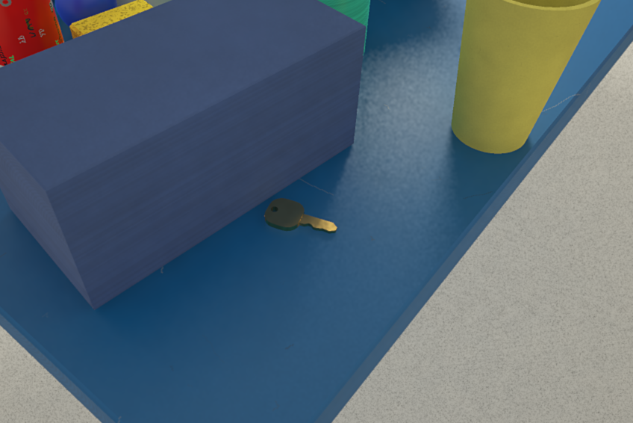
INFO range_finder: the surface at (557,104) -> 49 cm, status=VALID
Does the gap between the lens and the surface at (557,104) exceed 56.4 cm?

no

